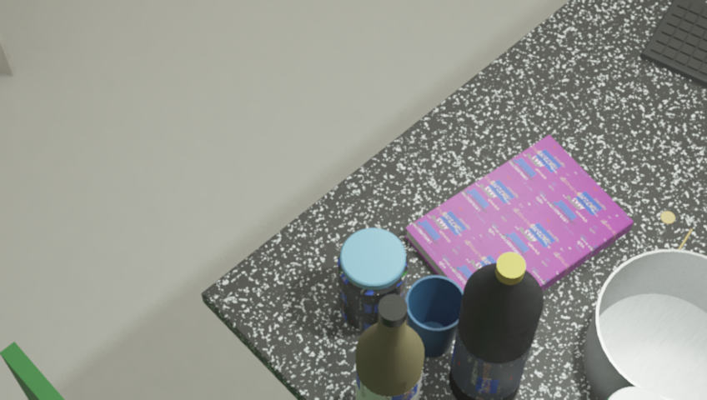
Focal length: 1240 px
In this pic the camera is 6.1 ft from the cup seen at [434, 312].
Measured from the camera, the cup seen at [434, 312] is 6.1 ft away.
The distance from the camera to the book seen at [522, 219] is 6.4 ft.
